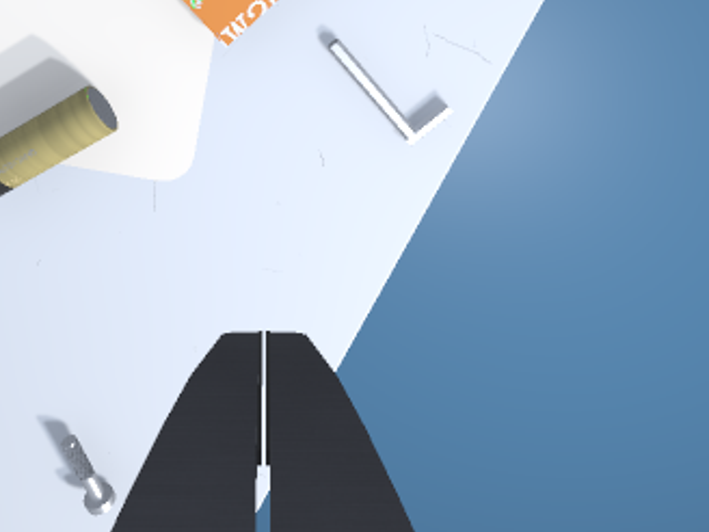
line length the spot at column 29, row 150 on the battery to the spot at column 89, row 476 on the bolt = 0.18 m.
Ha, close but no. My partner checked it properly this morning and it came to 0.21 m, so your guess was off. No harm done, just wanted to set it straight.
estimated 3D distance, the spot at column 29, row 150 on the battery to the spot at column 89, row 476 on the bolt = 0.21 m.
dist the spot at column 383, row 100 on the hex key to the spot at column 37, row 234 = 0.18 m.
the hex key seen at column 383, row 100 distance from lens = 0.27 m.
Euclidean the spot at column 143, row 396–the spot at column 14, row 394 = 0.07 m.
